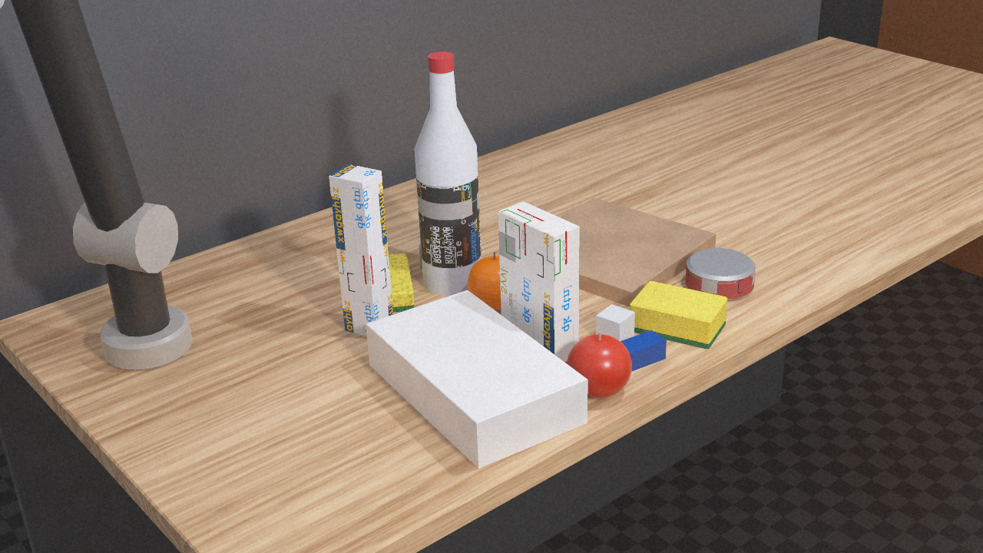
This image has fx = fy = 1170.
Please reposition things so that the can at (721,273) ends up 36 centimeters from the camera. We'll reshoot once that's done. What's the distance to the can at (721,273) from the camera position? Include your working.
Actual size ≈ 8.4 cm
Opposite edges: (685, 269), (754, 278)
Size in pixels = √((754 - 685)² + (278 - 269)²) = 70 px
Distance from the camera = focal length · actual size / size in pixels = 1170 · 8.4 / 70 = 140.4 cm
